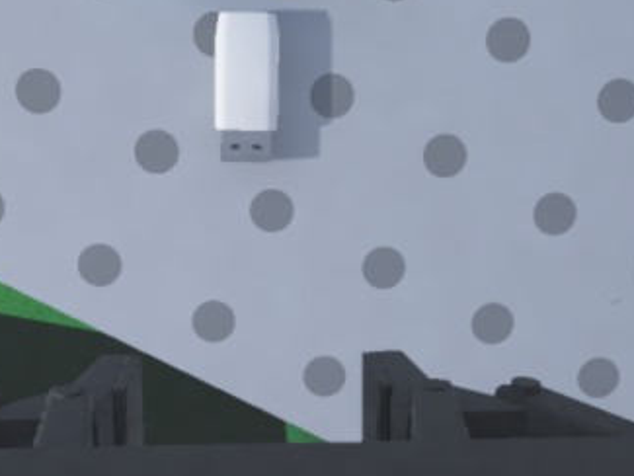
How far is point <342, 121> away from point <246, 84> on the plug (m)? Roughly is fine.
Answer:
0.03
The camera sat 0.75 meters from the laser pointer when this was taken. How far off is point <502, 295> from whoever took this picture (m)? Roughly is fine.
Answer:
0.22
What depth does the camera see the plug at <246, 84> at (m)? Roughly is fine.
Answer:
0.19
